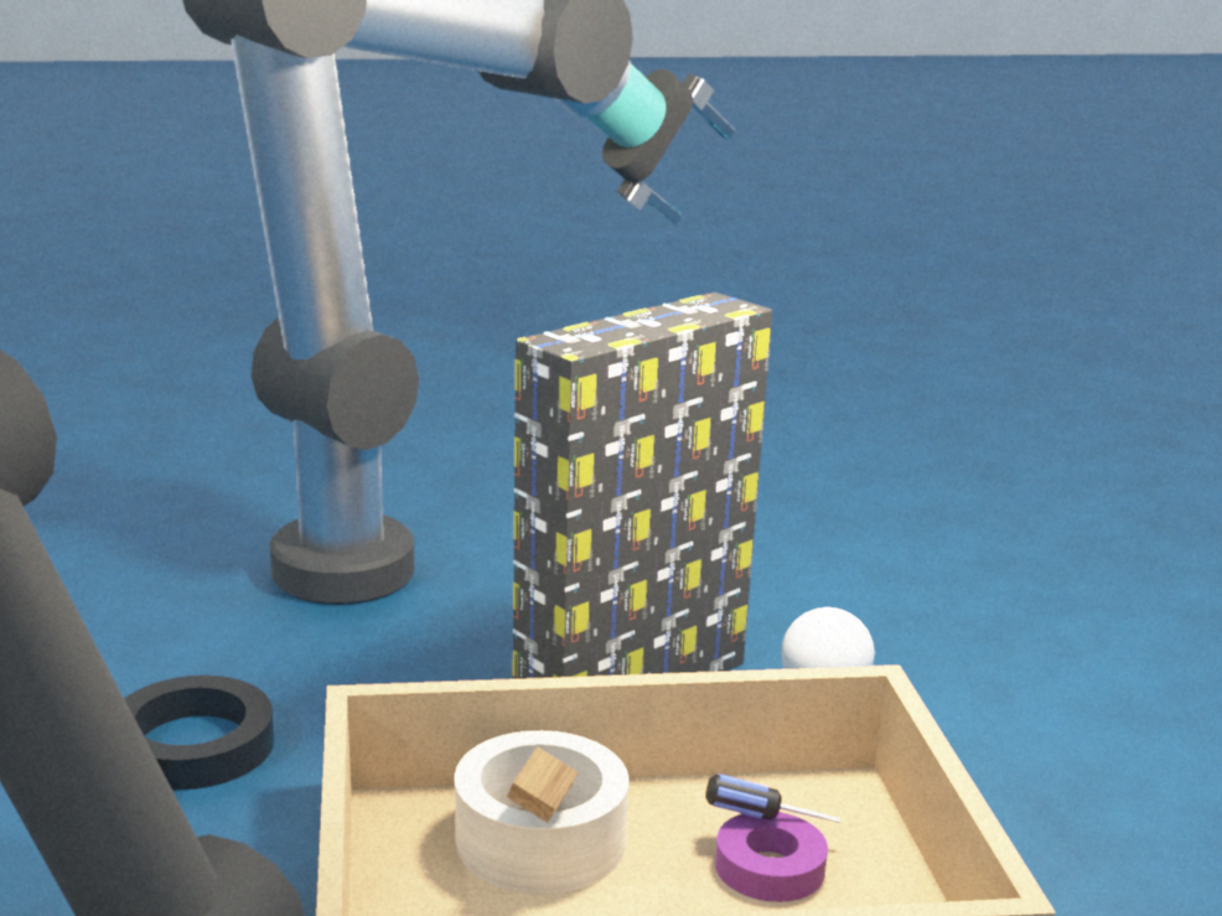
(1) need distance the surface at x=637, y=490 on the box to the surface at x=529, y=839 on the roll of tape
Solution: Estimated: 259 mm.
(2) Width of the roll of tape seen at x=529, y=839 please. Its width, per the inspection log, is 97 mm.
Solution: You said it's 97 mm.
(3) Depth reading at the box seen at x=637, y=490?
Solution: The camera is 975 mm from the box seen at x=637, y=490.
